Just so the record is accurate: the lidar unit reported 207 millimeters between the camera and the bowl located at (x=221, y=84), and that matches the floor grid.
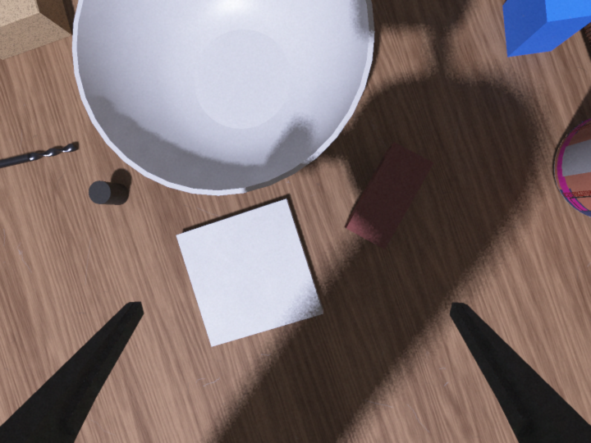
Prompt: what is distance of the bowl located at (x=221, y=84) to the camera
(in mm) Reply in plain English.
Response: The stated value is 207 millimeters.

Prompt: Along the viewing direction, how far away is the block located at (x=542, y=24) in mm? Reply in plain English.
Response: The camera is 163 millimeters from the block located at (x=542, y=24).

